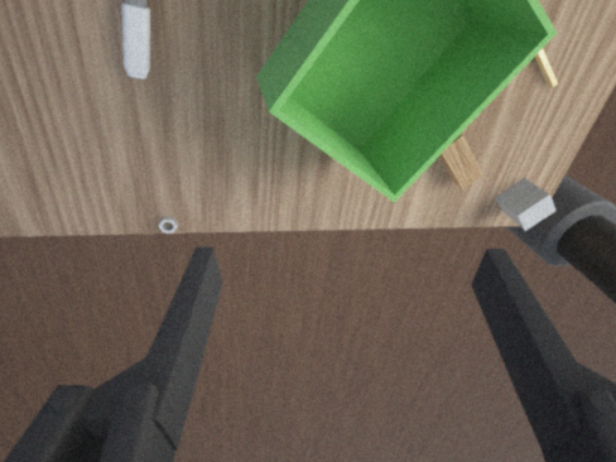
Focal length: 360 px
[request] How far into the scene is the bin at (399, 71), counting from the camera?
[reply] Approximately 0.271 m
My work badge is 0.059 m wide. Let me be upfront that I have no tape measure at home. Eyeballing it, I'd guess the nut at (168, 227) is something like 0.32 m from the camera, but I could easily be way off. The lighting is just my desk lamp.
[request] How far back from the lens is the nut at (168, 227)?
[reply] Approximately 0.309 m
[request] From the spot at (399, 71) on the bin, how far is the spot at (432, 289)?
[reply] Approximately 1.806 m
